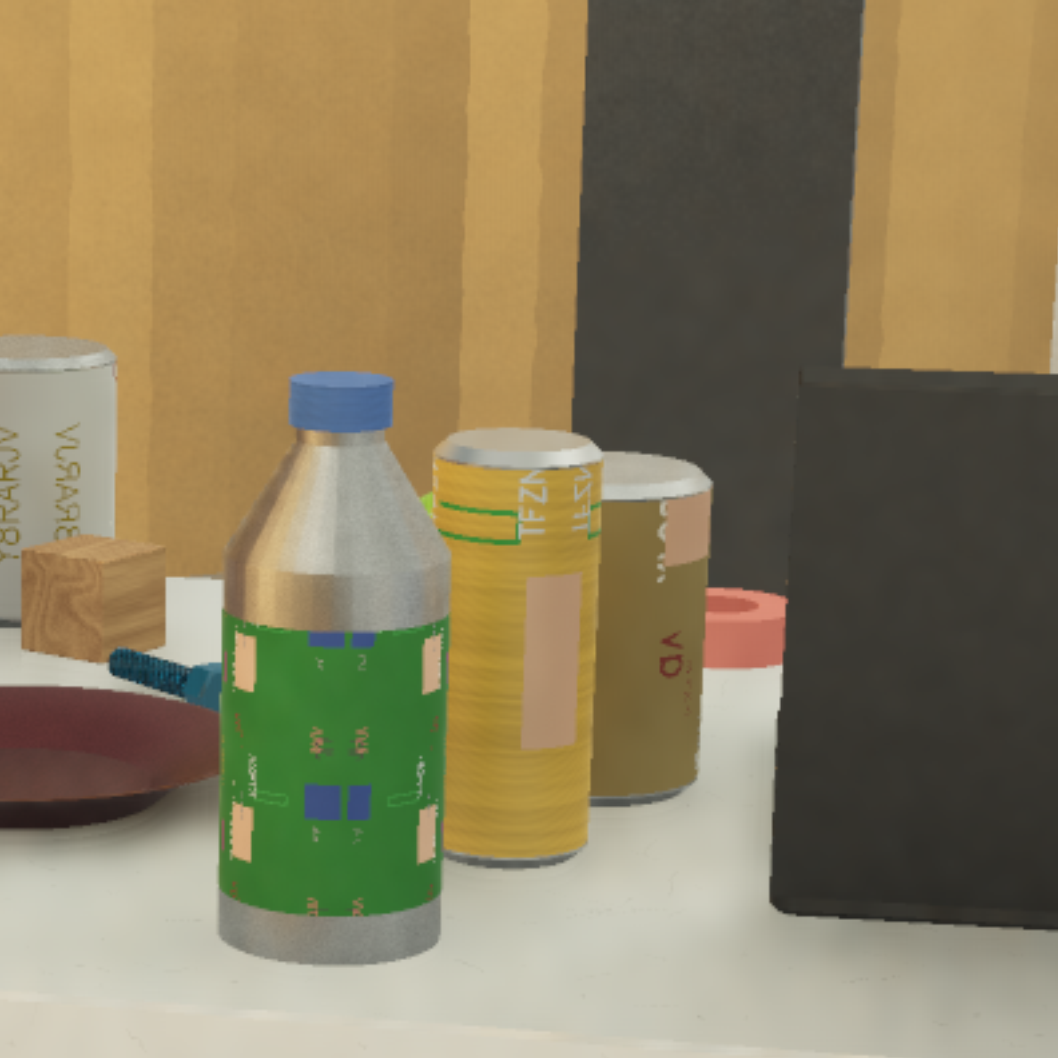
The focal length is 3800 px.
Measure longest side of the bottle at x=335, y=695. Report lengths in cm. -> ~17.2 cm.
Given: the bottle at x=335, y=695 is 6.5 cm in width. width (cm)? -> 6.5 cm.
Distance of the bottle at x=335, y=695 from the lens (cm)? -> ~108.5 cm.
